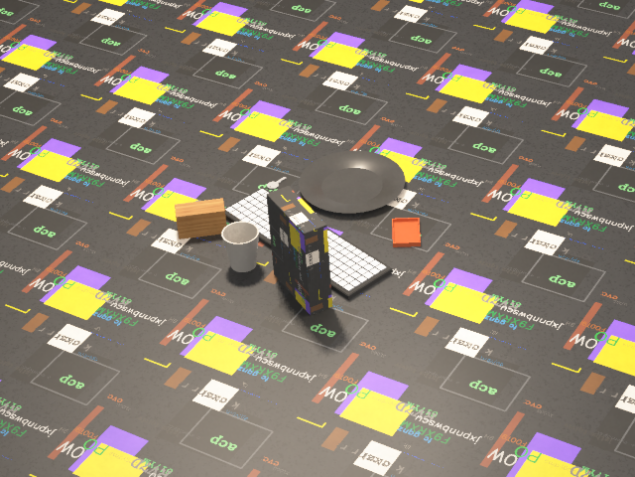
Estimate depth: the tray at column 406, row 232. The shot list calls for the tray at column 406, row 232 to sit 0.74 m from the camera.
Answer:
3.64 m
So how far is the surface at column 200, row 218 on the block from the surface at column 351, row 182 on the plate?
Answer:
0.38 m
